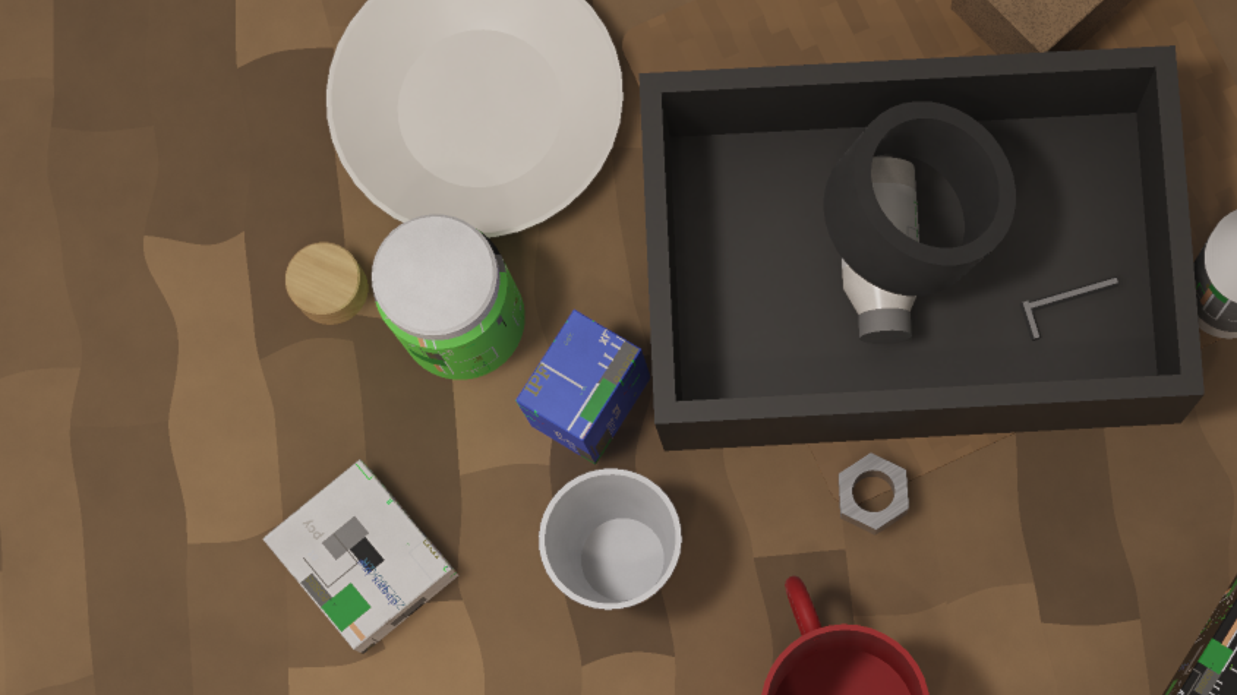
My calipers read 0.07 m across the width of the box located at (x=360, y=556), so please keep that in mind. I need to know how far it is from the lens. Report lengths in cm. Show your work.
Real size = 7.0 cm (as stated)
Endpoints: (312, 596), (409, 516)
Size in pixels = sqrt((409 - 312)**2 + (596 - 516)**2) = 126 px
Focal length ~ 2120 px
Depth = focal length * real size / size in pixels = 2120 * 7.0 / 126 = 117.8 cm
